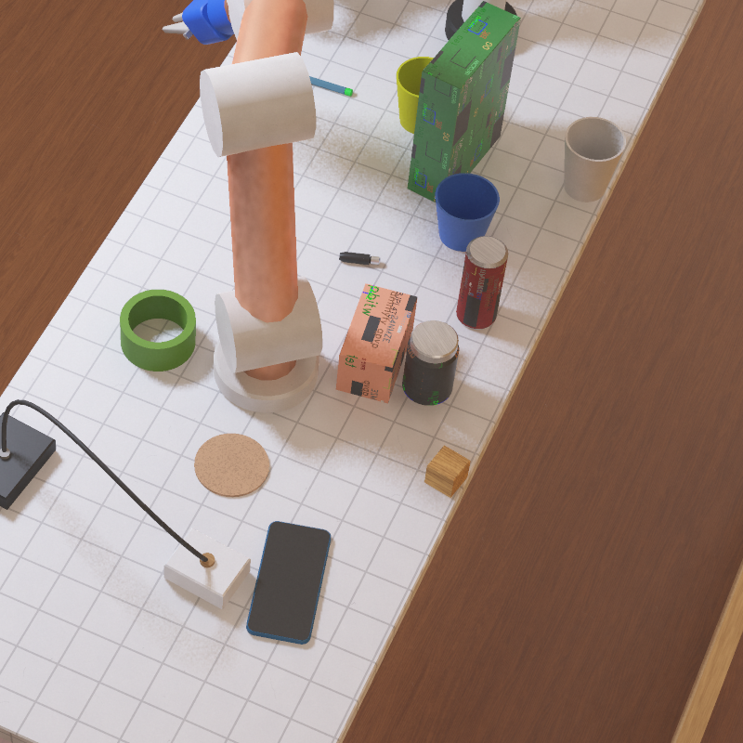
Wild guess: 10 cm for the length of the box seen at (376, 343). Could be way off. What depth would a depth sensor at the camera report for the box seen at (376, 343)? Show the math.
Physical size ≈ 14.0 cm
Opposite edges: (359, 394), (392, 291)
Apparent size = √((392 − 359)² + (394 − 291)²) = 108 px
Focal length ≈ 2160 px
Depth = focal length × physical size ÷ apparent size = 2160 × 14.0 ÷ 108 = 280.0 cm
